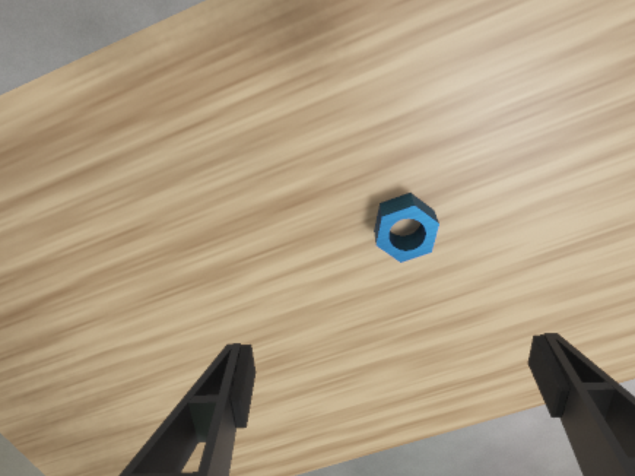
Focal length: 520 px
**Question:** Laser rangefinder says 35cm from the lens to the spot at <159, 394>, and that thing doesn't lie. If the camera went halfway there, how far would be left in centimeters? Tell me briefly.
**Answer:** That would be 17.5 centimeters.

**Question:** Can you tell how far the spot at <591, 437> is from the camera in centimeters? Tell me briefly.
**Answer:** The camera is 10.6 centimeters from the spot at <591, 437>.

